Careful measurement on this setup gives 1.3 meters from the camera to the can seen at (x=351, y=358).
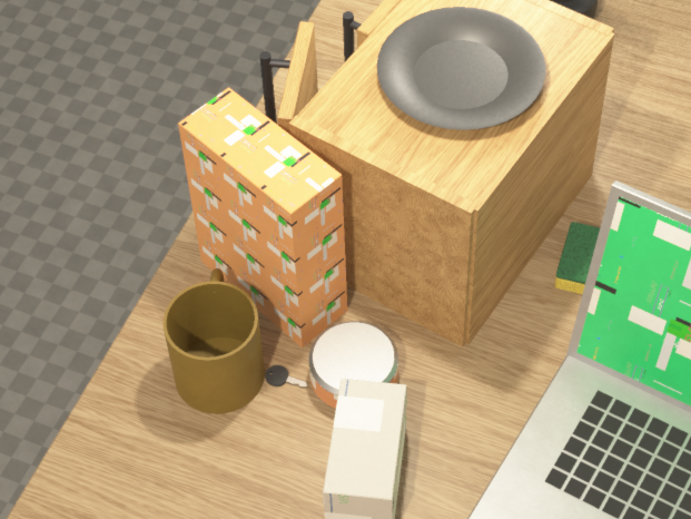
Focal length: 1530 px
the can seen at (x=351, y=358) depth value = 1.3 meters
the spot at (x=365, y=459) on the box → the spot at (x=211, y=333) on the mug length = 0.2 meters
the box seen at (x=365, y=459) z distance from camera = 1.2 meters
